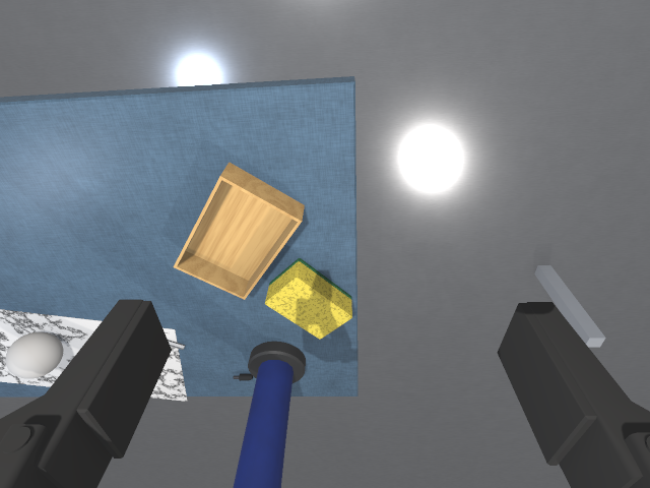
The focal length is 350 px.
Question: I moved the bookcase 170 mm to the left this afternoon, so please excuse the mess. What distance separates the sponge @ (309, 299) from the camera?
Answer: Roughly 430 mm.

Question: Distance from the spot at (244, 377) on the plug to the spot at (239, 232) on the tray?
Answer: Roughly 289 mm.

